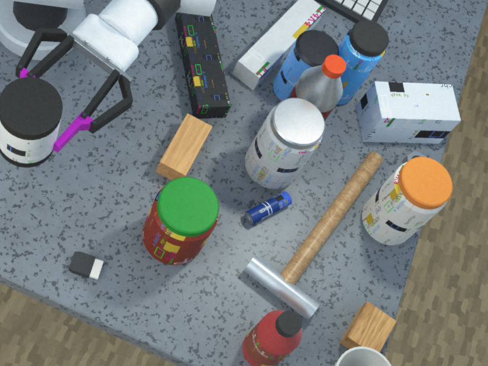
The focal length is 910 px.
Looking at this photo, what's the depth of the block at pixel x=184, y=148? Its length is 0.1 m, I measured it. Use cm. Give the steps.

True size = 10.0 cm (given)
Endpoints: (168, 177), (199, 120)
Size in the image = sqrt((199 - 168)^2 + (177 - 120)^2) = 65 px
Depth = focal length * true size / size in the image = 910 * 10.0 / 65 = 140.0 cm
